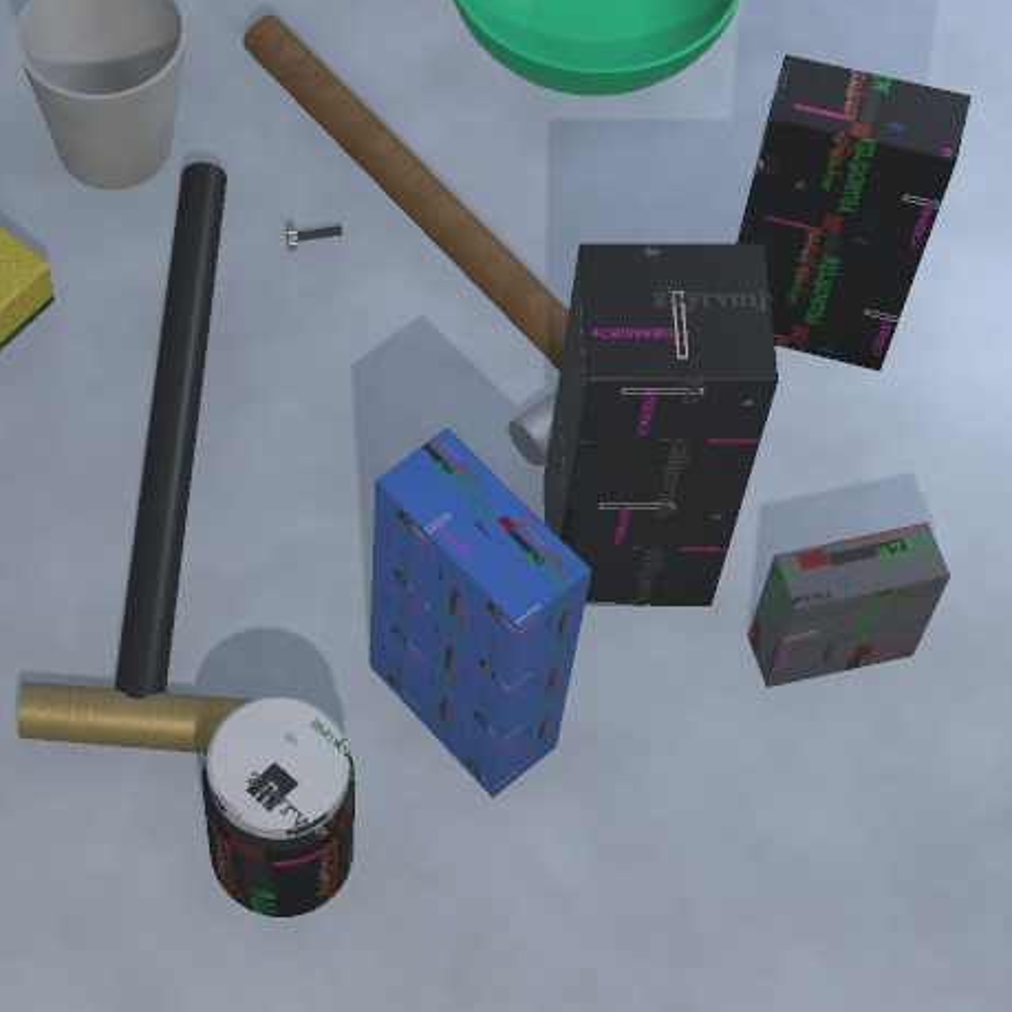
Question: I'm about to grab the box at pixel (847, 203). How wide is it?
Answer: About 85 mm

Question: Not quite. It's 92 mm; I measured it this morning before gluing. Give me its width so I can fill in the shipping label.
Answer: 92 mm

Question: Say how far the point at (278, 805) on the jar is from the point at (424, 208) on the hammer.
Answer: About 419 mm

